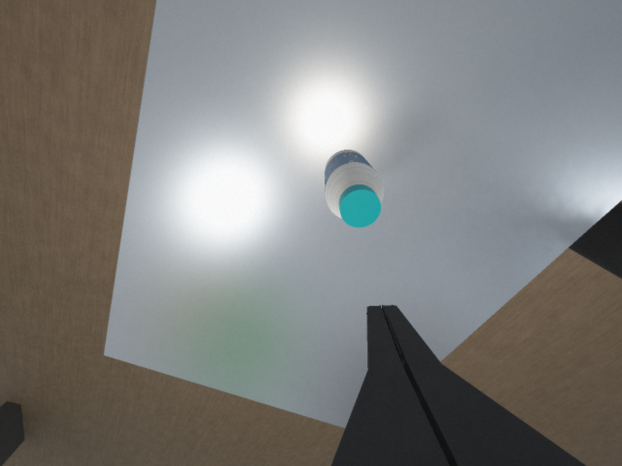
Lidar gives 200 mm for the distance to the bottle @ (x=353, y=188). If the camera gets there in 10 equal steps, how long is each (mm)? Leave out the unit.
20
